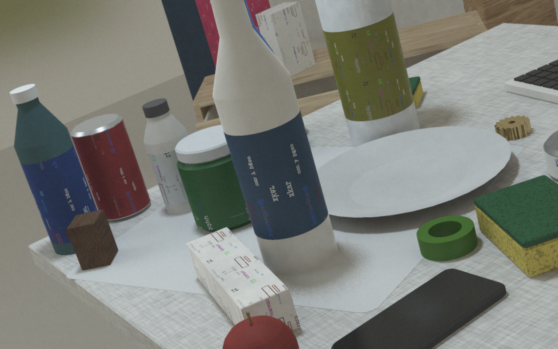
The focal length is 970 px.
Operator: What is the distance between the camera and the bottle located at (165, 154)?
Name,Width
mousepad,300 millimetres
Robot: around 1149 millimetres
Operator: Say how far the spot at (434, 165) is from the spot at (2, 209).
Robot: around 3641 millimetres
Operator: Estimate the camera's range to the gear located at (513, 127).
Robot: around 1110 millimetres
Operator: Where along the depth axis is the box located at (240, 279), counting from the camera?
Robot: around 879 millimetres
